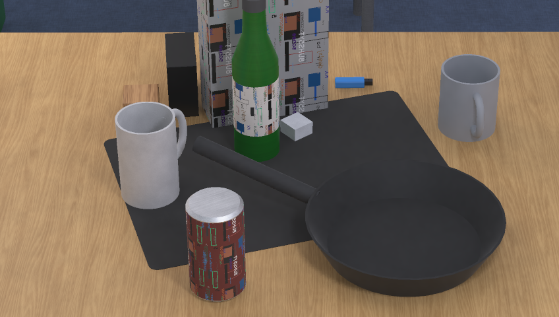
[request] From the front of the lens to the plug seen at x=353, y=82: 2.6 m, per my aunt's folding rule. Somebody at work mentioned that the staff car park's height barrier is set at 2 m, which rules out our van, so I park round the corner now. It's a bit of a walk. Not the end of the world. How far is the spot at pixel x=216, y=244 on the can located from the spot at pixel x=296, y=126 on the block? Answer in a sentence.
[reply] It comes to 0.44 m.
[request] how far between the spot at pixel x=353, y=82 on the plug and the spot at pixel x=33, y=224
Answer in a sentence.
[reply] I get 0.63 m.
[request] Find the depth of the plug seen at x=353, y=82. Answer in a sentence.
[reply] You said it's 2.6 m.
